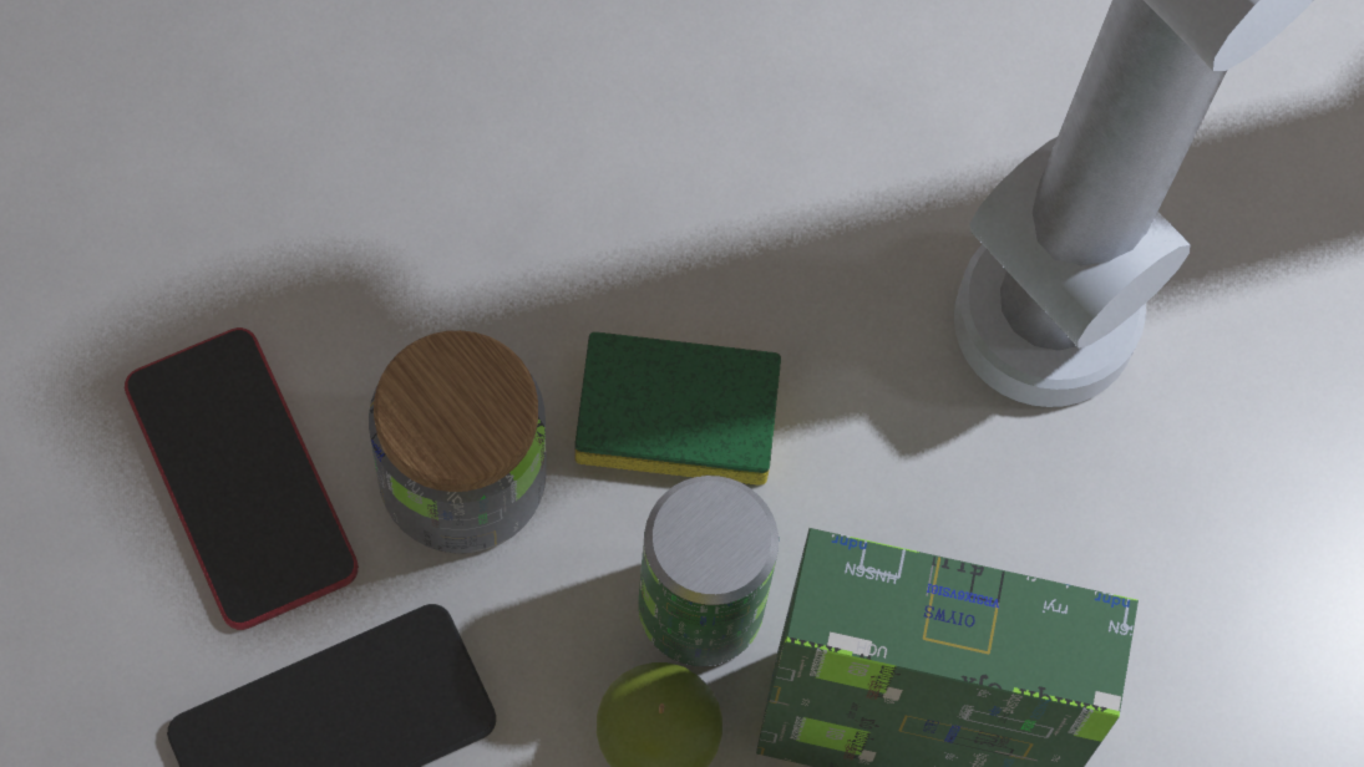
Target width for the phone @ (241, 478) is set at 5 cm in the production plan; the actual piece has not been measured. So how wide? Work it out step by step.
Depth ≈ 157.7 cm
Edge pixels: (175, 506), (305, 449)
Apparent size = sqrt((305 - 175)^2 + (506 - 449)^2) = 142 px
Focal length ≈ 2970 px
Real size = depth * apparent size / focal length = 157.7 * 142 / 2970 = 7.5 cm
